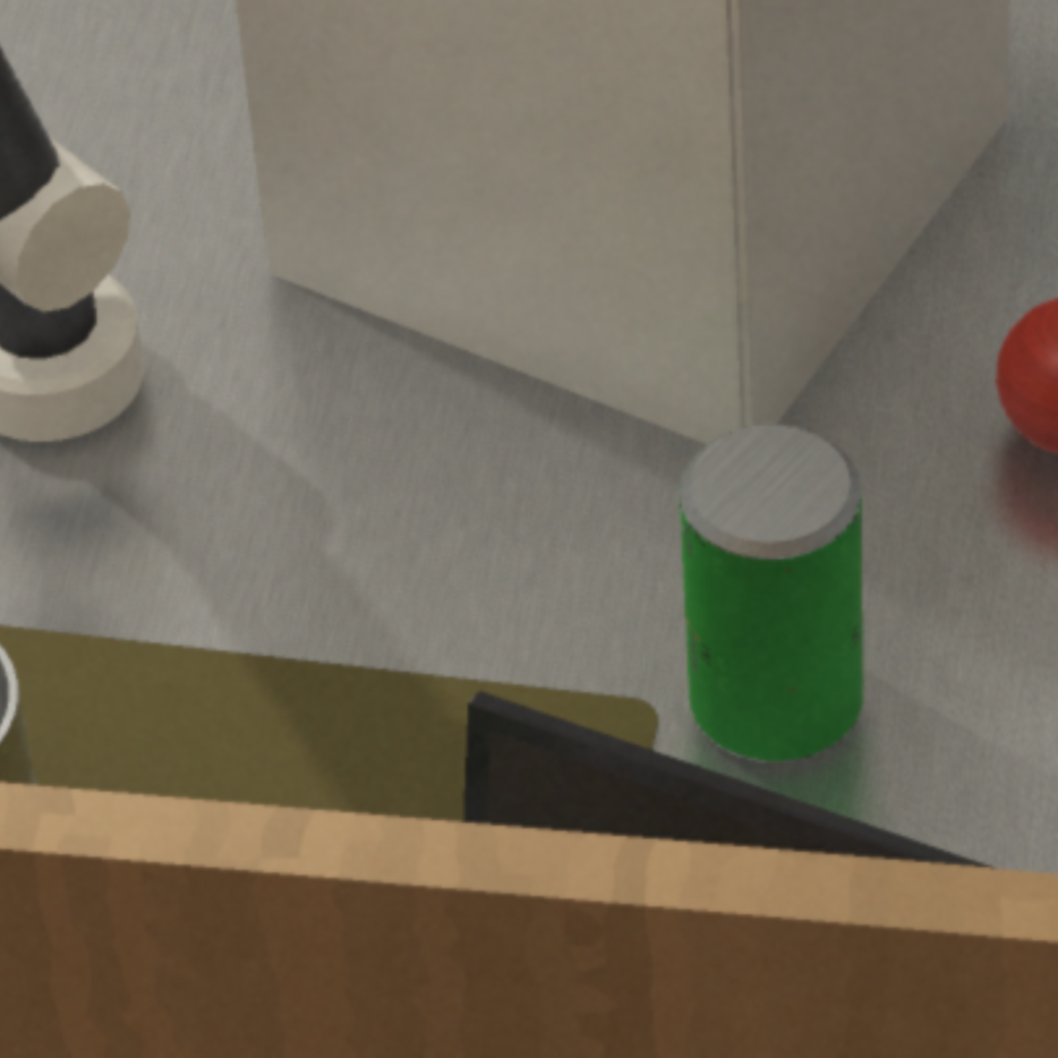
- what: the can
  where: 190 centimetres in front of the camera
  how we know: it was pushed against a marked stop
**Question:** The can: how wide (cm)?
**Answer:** approximately 6 centimetres

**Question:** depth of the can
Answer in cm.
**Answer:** 190 centimetres

